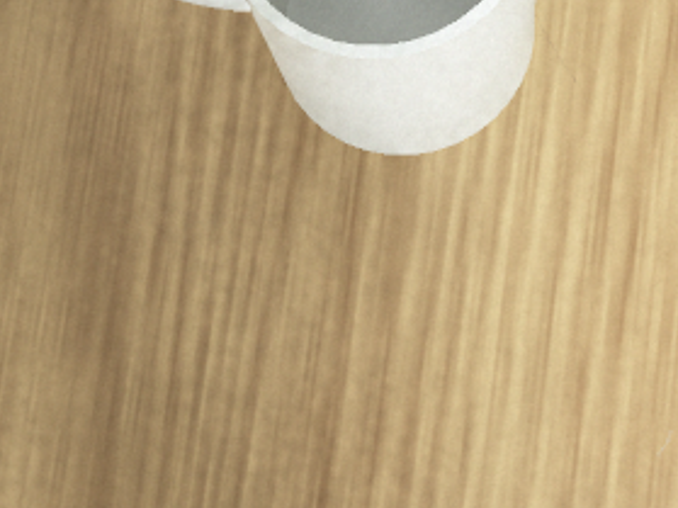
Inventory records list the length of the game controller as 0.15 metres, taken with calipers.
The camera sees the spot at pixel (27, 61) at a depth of 0.45 metres.
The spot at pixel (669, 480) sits 0.41 metres from the camera.
